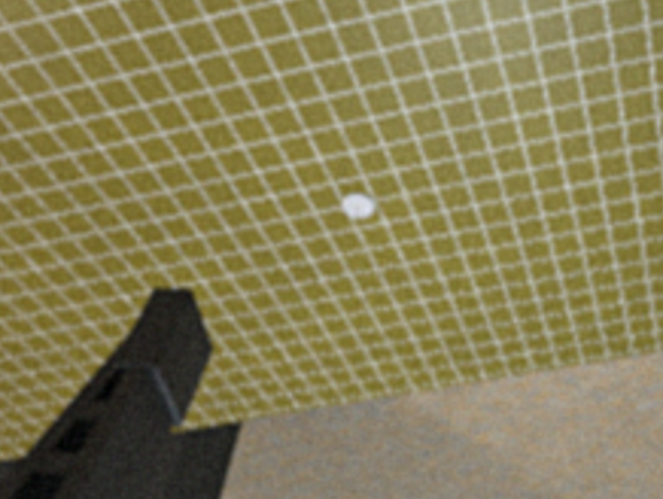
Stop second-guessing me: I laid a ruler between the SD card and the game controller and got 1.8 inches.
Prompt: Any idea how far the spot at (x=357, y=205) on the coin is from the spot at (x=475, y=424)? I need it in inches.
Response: 69.6 inches

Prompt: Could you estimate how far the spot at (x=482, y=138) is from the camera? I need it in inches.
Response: 17.9 inches

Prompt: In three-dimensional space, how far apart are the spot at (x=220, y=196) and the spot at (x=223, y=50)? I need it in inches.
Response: 4.8 inches

